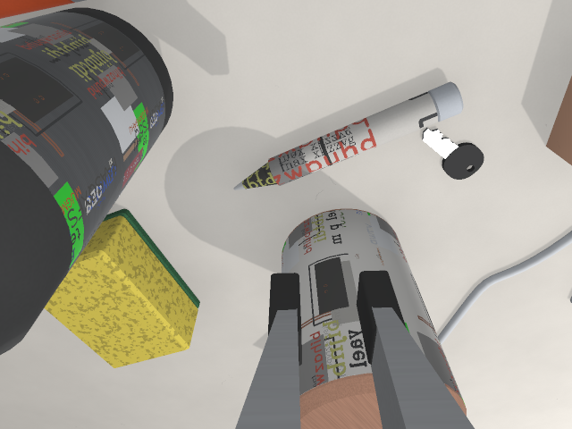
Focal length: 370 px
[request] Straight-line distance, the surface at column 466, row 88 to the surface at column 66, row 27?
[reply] Approximately 169 mm
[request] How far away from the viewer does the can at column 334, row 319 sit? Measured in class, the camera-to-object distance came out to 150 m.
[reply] It looks closer to 151 mm, so I'd double-check that 150 m.
